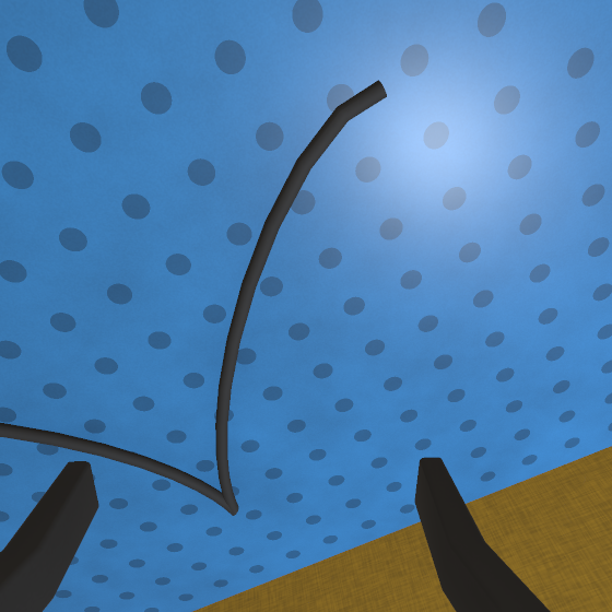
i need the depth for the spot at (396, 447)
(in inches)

10.4

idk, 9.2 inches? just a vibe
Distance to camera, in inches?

10.4

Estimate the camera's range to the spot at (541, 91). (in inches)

6.6

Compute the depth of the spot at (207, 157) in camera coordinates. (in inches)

6.4

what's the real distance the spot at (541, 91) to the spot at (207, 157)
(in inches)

4.7

